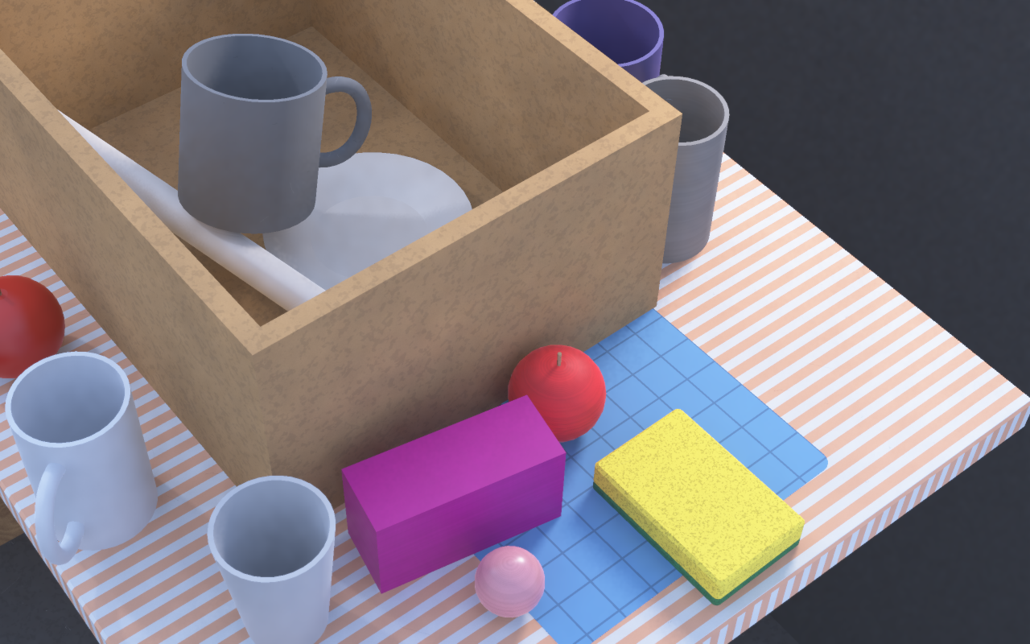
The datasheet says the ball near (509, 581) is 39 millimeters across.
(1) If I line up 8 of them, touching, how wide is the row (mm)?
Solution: 312 millimeters.
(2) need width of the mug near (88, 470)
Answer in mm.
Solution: Around 66 millimeters.
